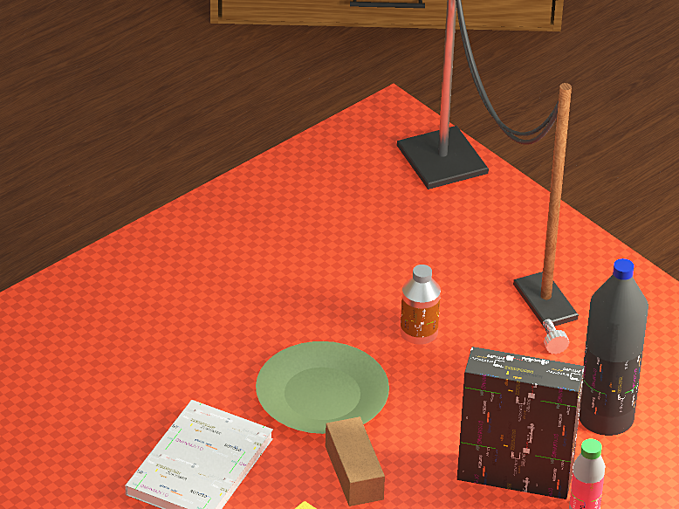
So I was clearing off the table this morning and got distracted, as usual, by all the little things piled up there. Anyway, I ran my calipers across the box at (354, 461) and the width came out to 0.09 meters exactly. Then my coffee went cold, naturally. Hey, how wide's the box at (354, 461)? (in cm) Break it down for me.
Real size ≈ 9.0 cm (as stated)
Answer: 9.0 cm
